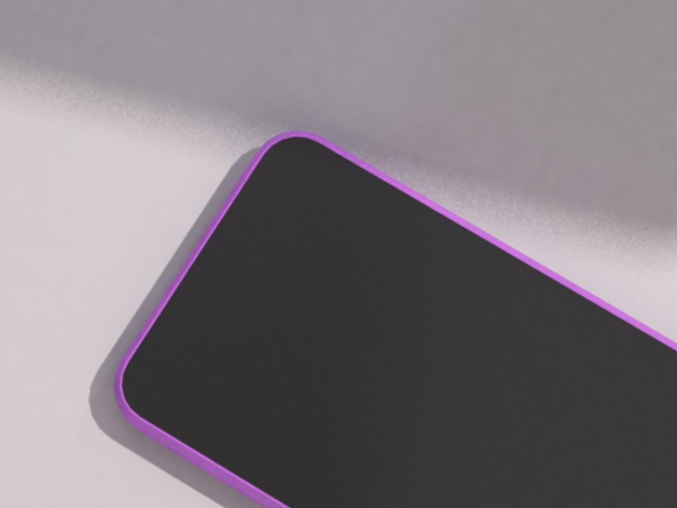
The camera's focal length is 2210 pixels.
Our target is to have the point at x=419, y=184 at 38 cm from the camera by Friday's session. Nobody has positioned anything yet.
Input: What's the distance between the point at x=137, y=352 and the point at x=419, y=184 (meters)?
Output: 0.074
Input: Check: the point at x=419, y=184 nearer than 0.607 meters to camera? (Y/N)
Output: Y
